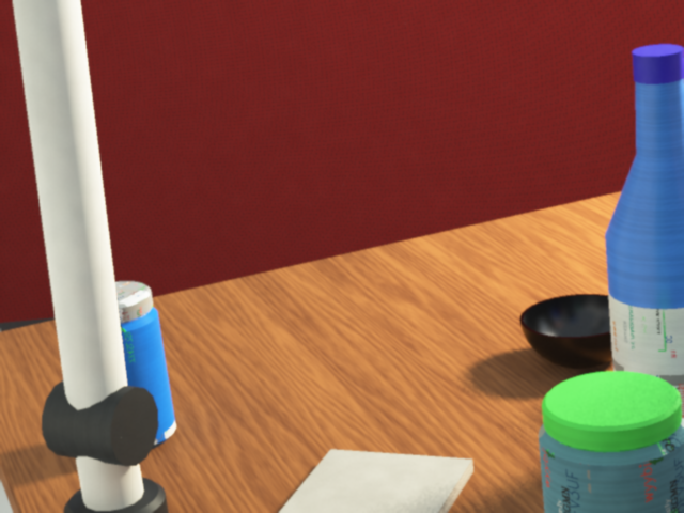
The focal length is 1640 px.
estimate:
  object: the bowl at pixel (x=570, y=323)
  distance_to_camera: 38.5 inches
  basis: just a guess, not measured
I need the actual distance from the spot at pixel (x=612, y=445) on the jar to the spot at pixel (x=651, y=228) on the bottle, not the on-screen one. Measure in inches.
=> 7.4 inches.
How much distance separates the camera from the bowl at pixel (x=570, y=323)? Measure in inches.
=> 52.8 inches.
